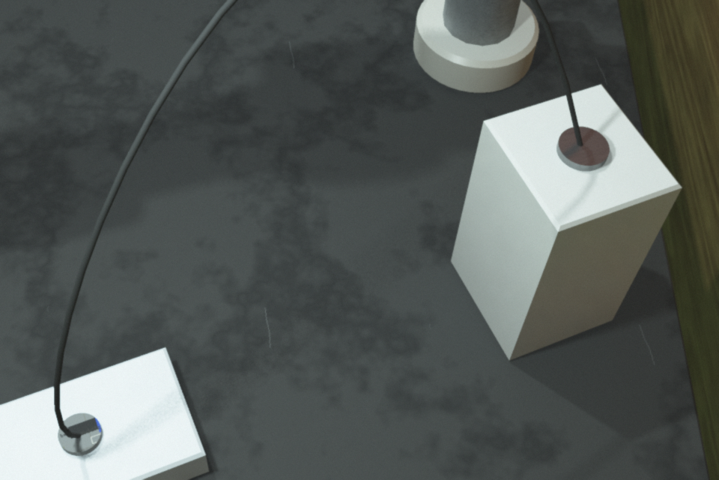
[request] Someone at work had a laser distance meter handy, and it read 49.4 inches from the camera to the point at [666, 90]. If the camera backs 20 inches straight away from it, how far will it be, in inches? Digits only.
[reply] 69.4
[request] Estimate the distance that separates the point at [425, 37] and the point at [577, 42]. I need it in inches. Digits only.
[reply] 5.6
